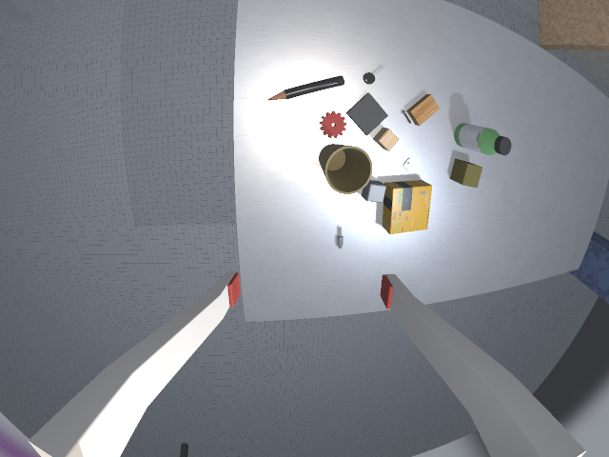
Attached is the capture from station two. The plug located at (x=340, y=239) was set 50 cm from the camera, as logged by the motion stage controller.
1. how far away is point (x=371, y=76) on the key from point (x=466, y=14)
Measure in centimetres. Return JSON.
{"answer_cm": 25}
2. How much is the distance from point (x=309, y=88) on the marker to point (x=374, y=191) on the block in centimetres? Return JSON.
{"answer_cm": 19}
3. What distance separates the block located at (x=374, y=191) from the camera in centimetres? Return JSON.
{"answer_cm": 45}
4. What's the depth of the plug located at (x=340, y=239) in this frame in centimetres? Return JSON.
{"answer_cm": 50}
